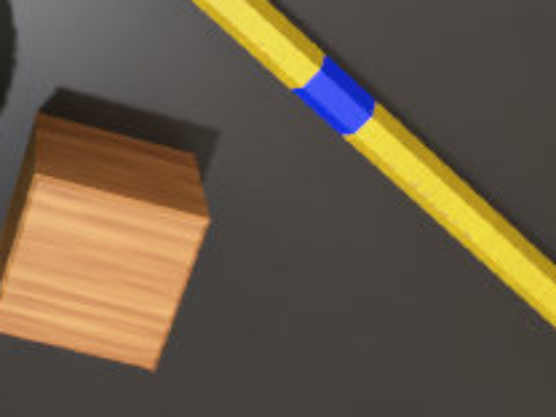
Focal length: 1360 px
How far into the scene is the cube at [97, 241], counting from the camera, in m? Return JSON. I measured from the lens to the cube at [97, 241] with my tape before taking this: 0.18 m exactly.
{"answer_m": 0.18}

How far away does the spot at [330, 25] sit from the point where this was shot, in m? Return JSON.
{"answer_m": 0.198}

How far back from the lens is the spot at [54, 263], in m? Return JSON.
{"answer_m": 0.18}

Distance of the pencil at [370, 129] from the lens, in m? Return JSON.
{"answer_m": 0.199}

